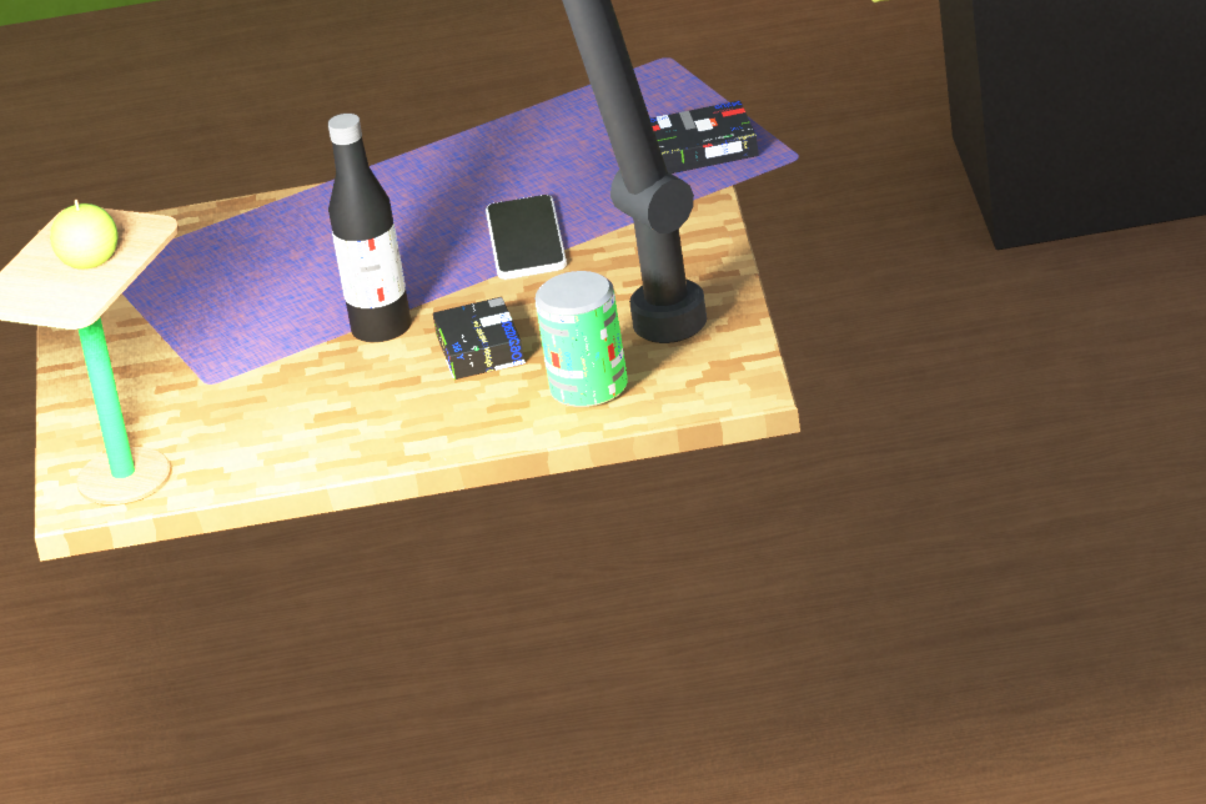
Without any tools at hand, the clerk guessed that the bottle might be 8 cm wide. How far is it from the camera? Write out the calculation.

Actual span ≈ 6.0 cm
Endpoints: (332, 233), (394, 222)
Span in the image = √((394 - 332)² + (233 - 222)²) = 63 px
Focal length ≈ 4190 px
Distance = focal length · actual span / span in the image = 4190 · 6.0 / 63 = 399.0 cm
